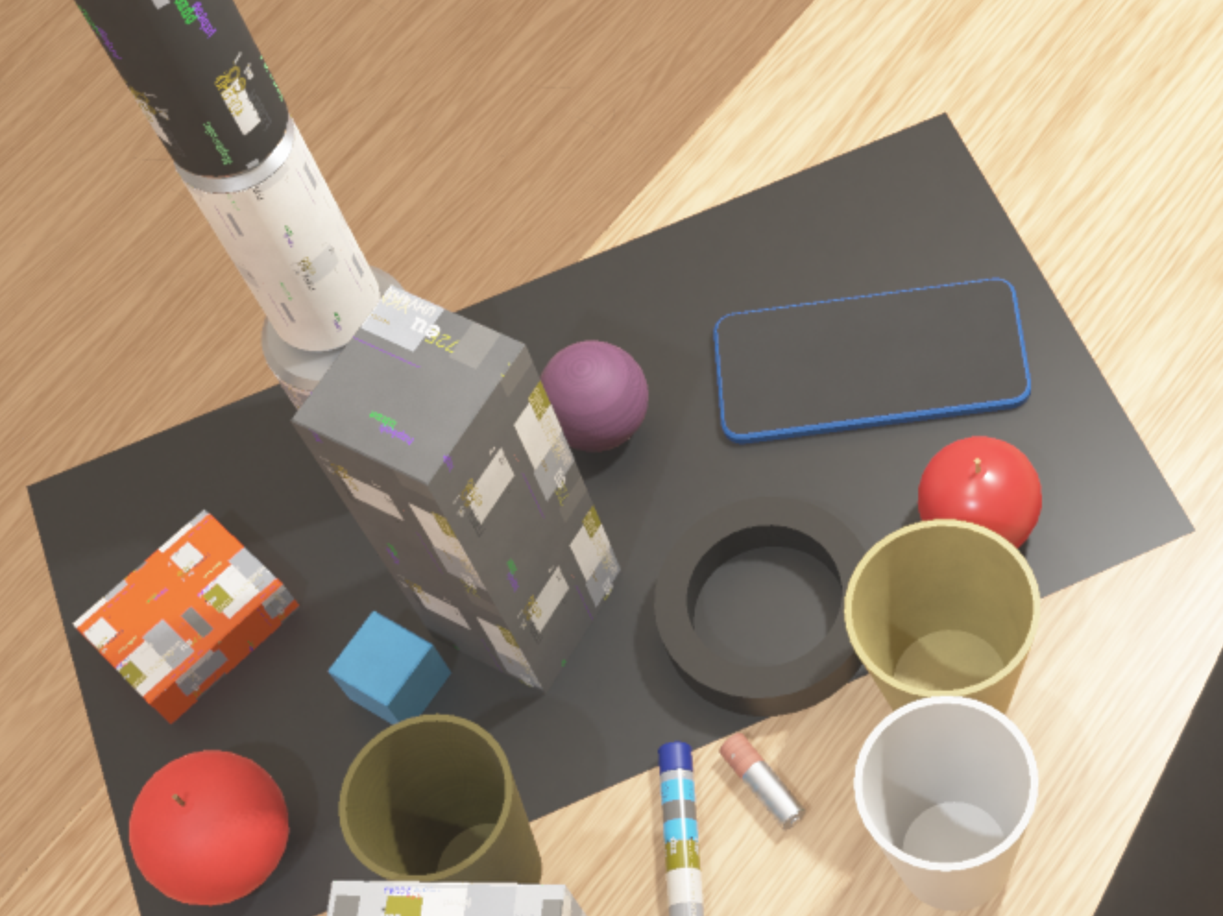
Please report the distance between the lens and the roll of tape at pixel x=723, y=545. 39.2 inches
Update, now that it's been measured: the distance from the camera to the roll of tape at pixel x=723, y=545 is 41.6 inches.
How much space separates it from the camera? 41.6 inches
